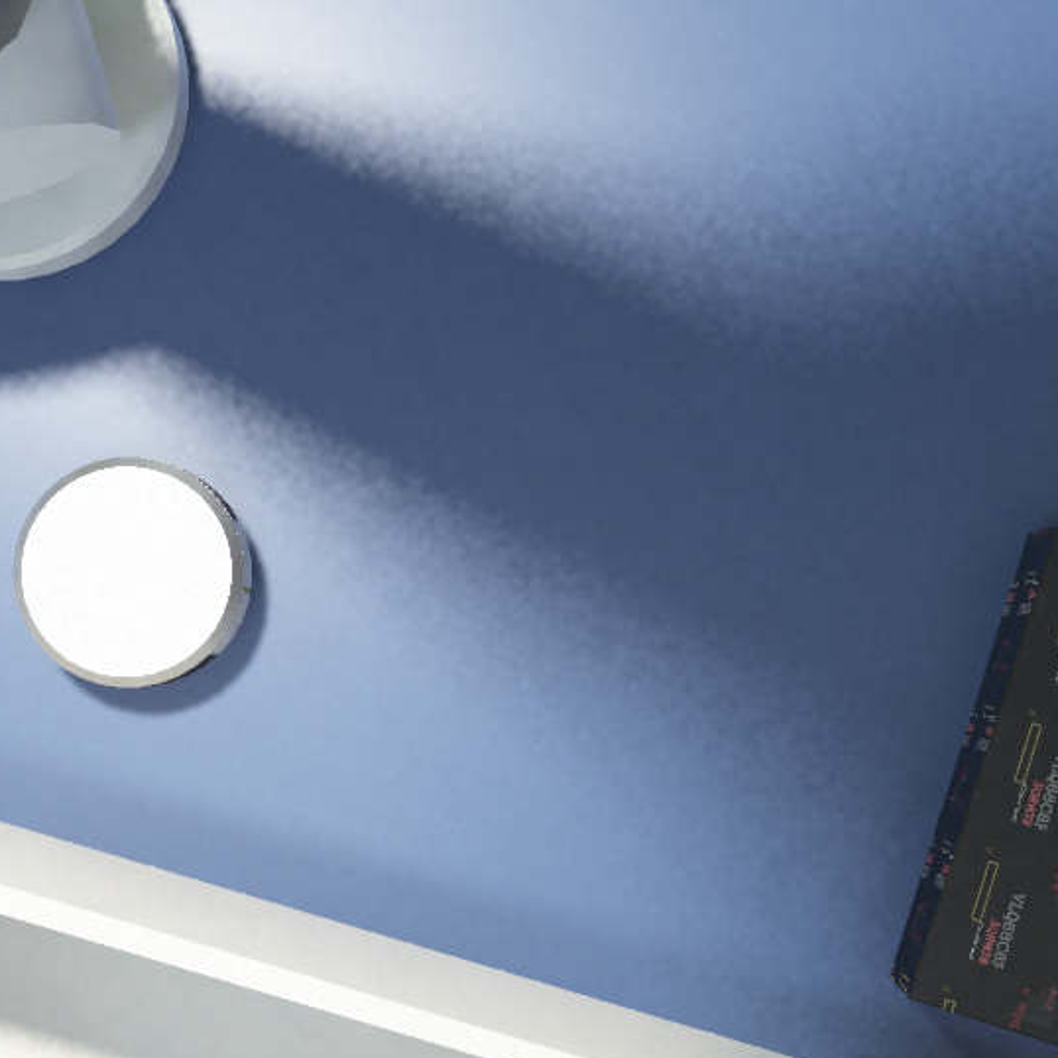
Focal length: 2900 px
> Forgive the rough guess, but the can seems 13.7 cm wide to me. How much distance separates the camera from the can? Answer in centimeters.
106.1
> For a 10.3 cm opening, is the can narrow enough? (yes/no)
Yes
